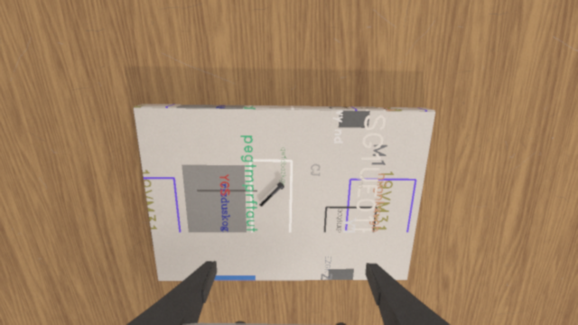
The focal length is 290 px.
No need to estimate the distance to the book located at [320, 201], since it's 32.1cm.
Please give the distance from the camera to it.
32.1cm
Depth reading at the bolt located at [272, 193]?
31cm
